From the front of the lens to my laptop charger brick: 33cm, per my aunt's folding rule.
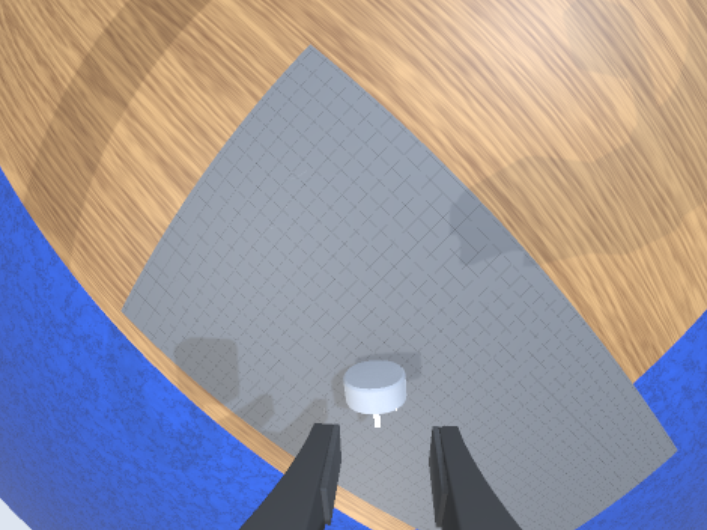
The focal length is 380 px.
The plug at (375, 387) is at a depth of 24cm.
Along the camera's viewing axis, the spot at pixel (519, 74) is 21cm out.
